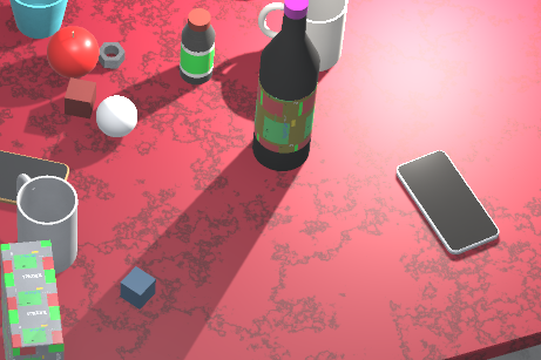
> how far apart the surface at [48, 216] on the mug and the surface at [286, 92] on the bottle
0.35 m.
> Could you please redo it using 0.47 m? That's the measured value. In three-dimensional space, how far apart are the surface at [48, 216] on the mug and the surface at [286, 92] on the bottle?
0.47 m.
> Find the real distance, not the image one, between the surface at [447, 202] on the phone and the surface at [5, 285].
0.89 m.
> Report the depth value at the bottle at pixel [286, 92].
4.97 m.
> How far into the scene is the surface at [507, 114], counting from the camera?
5.26 m.
